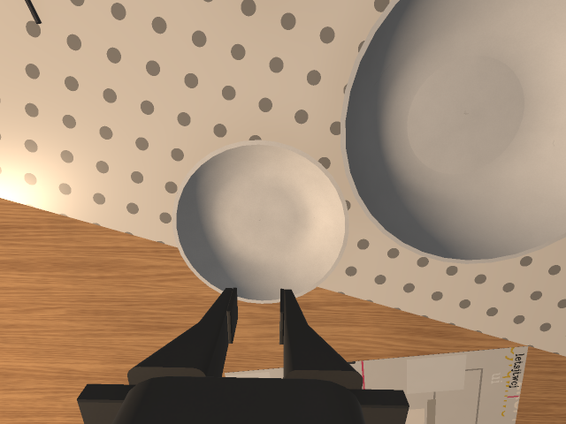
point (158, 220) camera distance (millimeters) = 252
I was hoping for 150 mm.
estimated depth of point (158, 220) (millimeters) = 252
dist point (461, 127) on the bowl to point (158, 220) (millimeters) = 242
